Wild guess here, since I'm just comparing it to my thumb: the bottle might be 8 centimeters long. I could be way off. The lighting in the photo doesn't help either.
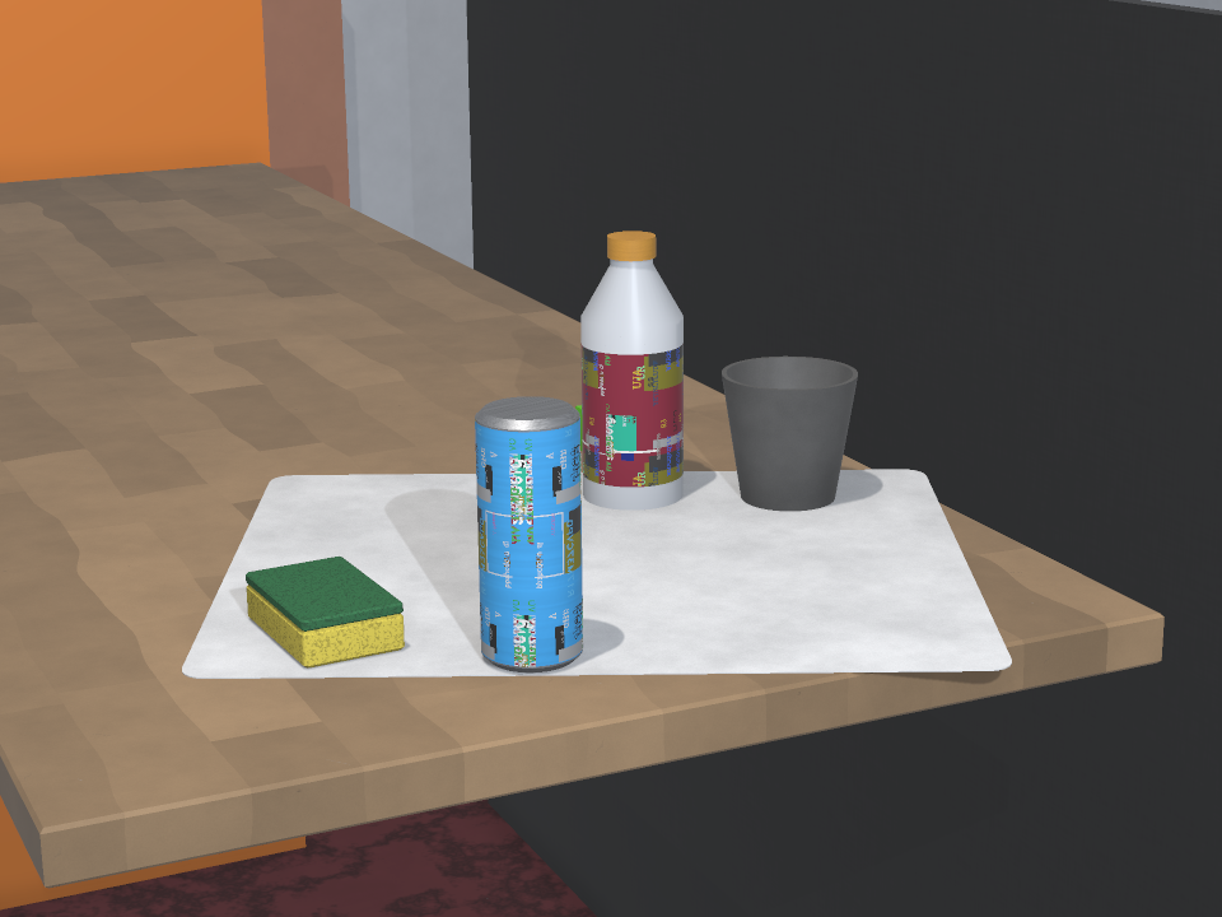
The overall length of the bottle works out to 17.3 centimeters.
